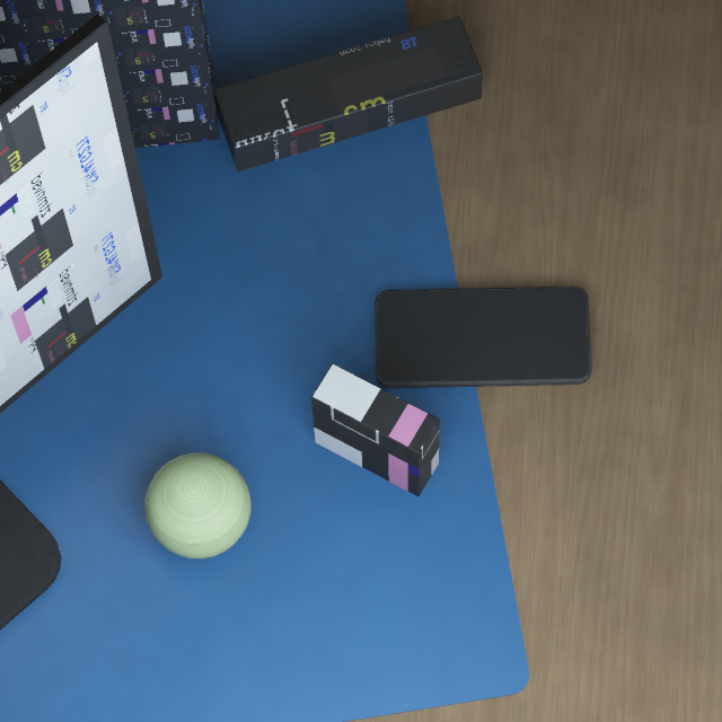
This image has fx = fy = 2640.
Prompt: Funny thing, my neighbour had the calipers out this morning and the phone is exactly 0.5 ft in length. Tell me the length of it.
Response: 0.5 ft

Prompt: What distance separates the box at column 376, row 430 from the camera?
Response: roughly 5.8 ft

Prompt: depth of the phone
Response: roughly 6.2 ft

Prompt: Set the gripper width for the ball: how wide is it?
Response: roughly 0.2 ft

